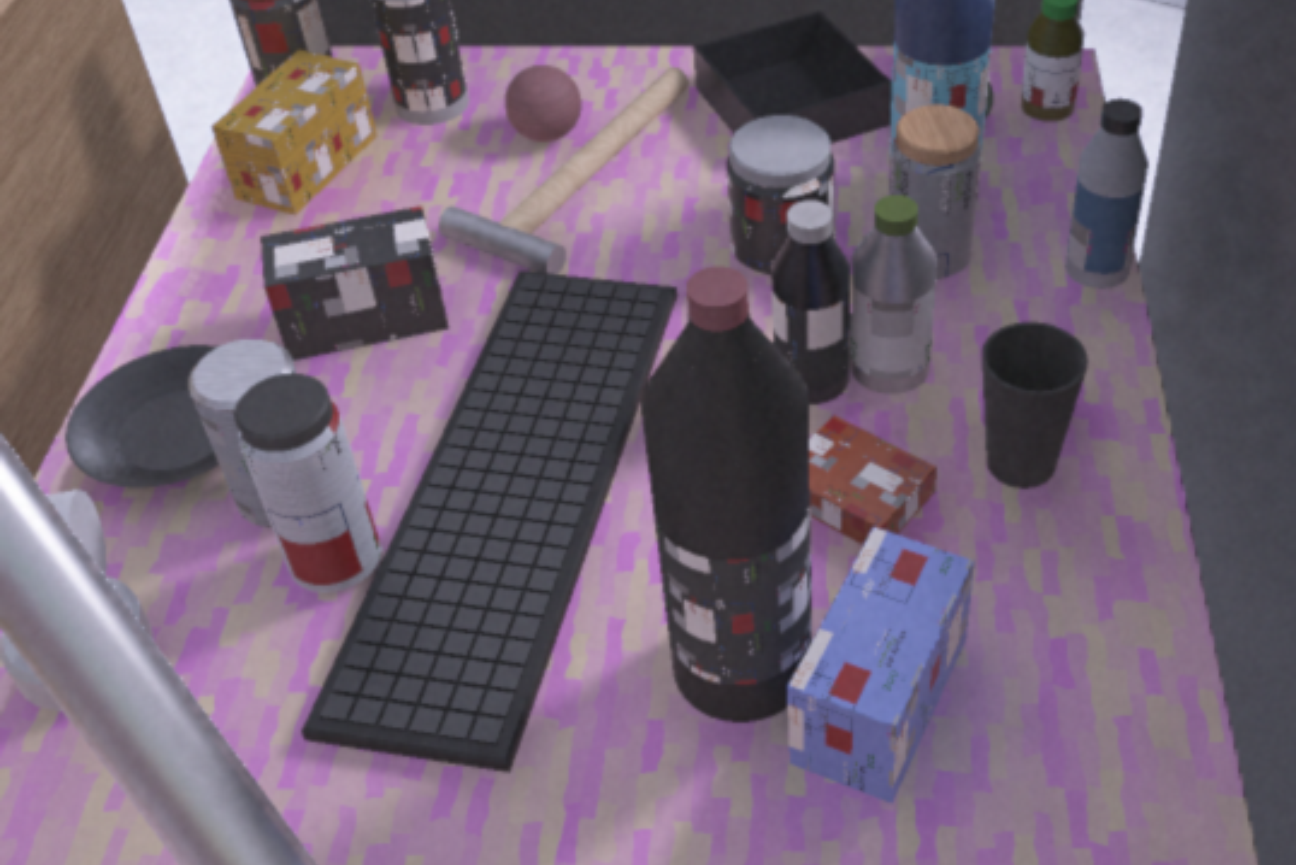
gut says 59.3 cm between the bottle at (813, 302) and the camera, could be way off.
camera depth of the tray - 142.5 cm
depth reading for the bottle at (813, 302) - 104.9 cm
